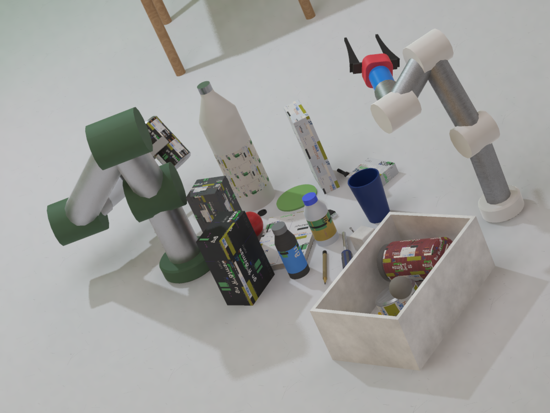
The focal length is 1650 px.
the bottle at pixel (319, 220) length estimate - 0.12 m
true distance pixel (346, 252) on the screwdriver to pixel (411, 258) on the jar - 0.27 m
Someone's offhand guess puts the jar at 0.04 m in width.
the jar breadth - 0.08 m
